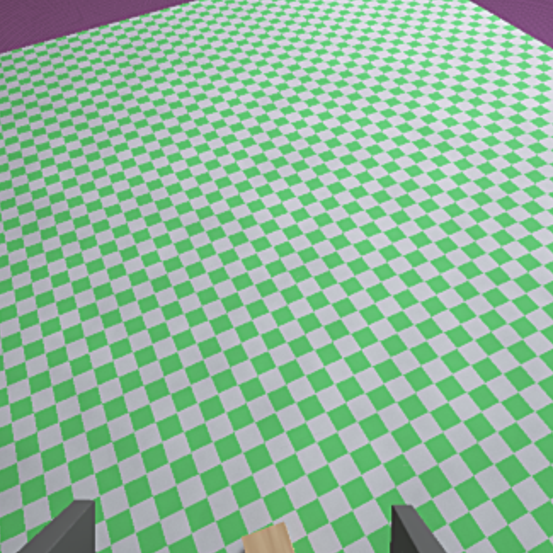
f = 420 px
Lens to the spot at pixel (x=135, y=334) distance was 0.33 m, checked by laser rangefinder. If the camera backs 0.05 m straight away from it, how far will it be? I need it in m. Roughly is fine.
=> 0.38 m.
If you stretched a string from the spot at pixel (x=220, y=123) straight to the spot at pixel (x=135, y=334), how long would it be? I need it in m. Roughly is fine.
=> 0.28 m.
